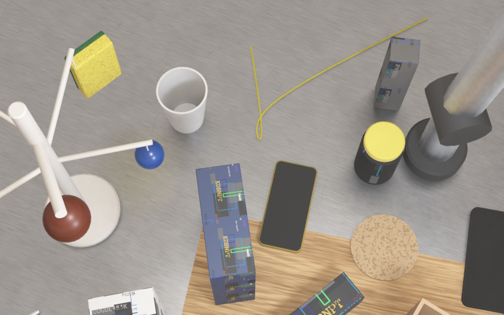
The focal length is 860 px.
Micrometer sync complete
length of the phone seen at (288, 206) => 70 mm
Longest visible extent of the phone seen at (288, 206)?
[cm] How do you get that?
True size ≈ 7.0 cm (as stated)
No estimate is needed, so the answer is 7.0 cm.
